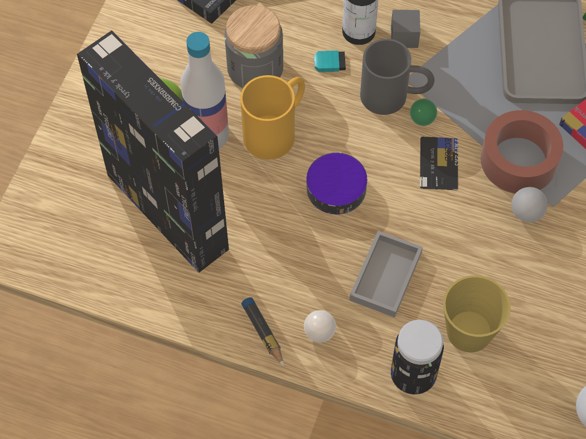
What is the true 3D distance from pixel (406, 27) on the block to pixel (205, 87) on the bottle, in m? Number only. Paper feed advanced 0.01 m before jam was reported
0.36

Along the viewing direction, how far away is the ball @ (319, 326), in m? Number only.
1.75

